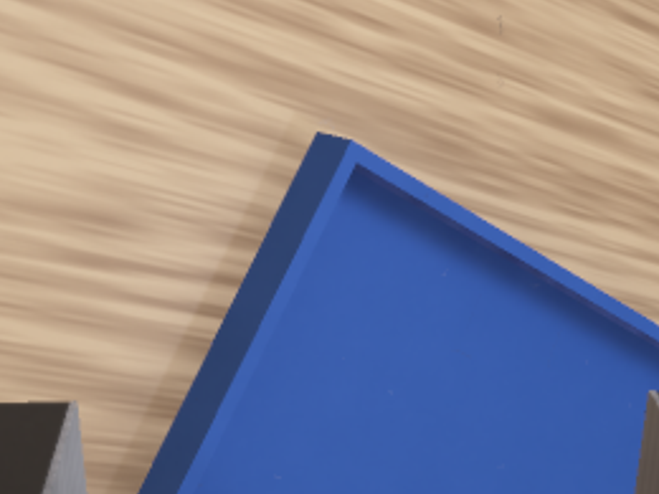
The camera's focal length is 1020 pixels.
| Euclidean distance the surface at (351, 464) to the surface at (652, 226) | 4.5 in. |
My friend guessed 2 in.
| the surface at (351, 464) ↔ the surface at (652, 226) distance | 4.5 in. |
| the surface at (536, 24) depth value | 10.5 in. |
